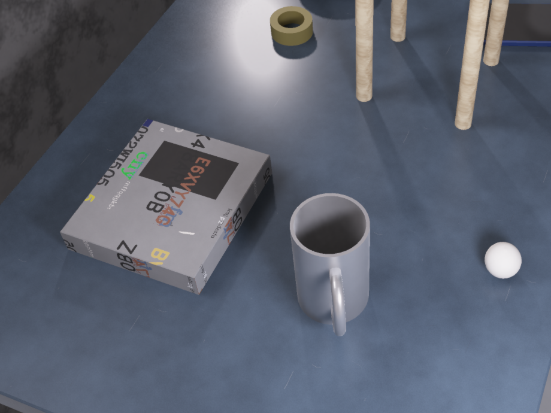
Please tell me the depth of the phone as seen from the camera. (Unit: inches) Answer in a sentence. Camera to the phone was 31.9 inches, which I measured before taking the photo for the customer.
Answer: That's 31.9 inches.
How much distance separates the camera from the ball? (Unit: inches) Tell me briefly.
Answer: Depth: 24 inches.
